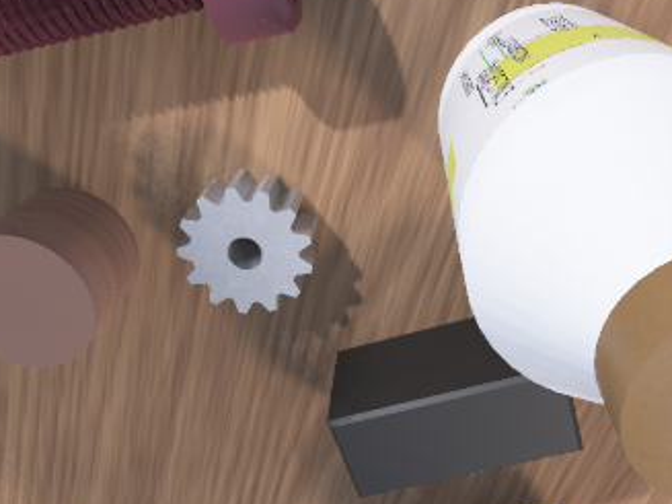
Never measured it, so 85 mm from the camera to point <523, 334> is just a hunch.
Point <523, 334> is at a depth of 110 mm.
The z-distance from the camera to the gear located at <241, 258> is 220 mm.
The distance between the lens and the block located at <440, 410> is 199 mm.
